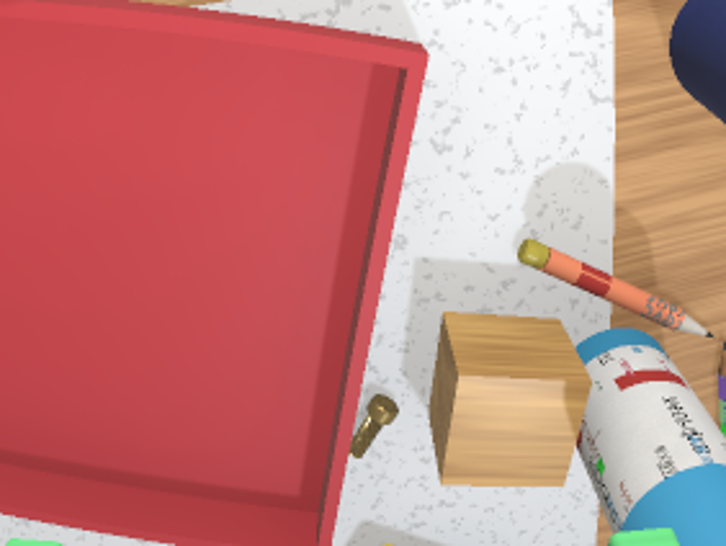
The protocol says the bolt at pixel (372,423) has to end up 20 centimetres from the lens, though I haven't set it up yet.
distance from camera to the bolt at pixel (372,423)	30.5 centimetres
